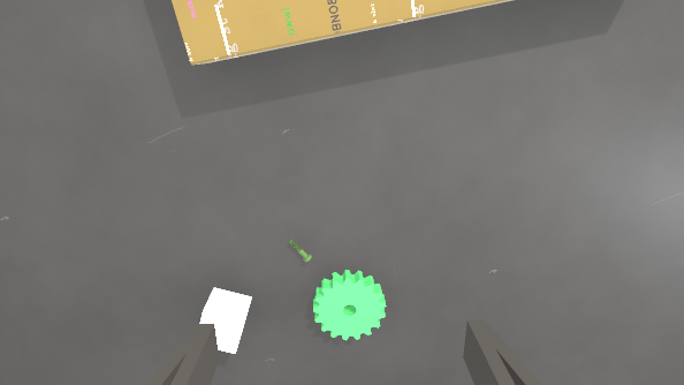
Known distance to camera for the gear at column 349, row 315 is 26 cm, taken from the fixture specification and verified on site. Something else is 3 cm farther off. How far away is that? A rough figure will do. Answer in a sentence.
It works out to 29 cm.
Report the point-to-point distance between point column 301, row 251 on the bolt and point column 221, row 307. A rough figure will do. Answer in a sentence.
It comes to 6 cm.
